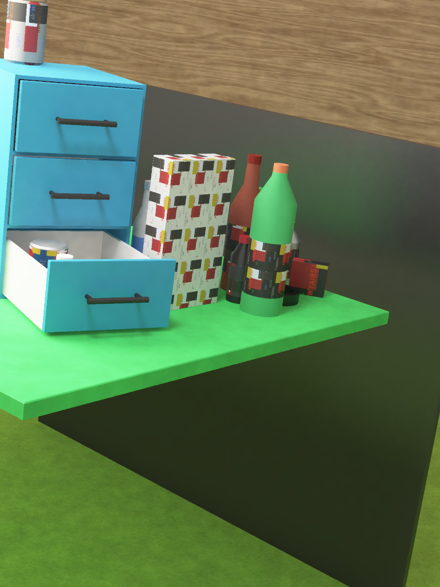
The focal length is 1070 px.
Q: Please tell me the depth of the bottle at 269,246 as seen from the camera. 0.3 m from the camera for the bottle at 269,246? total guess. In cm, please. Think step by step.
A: True size: about 8.6 cm
Opposite edges: (249, 236), (291, 242)
Apparent size = sqrt((291 - 249)^2 + (242 - 236)^2) = 42 px
Distance = focal length * true size / apparent size = 1070 * 8.6 / 42 = 219.1 cm
